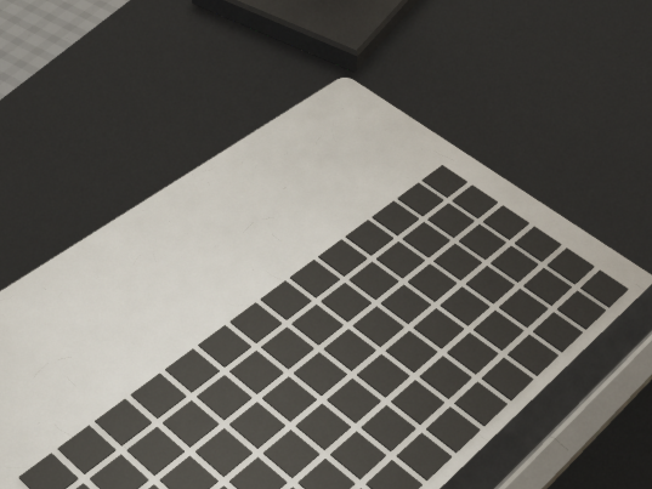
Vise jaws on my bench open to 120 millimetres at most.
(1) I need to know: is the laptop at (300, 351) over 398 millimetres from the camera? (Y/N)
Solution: Y
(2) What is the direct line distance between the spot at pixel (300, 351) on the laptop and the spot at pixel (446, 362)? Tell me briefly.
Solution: Looks like 63 millimetres.
